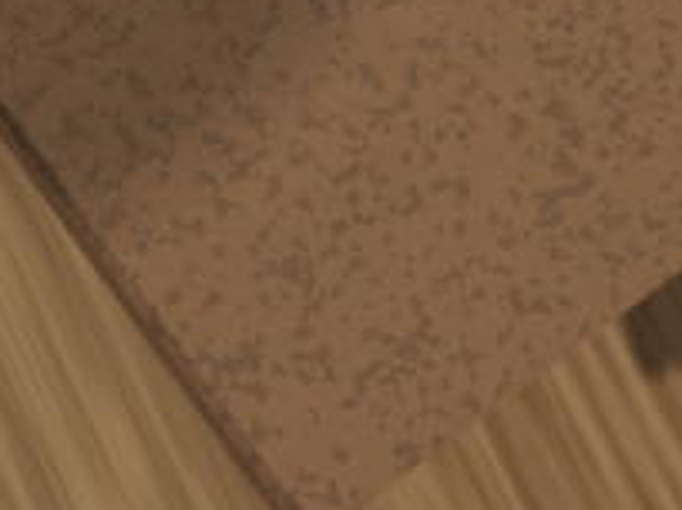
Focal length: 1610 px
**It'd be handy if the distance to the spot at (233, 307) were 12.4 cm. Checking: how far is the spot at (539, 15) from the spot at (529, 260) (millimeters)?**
16 millimetres

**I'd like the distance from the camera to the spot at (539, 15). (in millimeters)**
107 millimetres

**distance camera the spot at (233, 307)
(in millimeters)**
102 millimetres

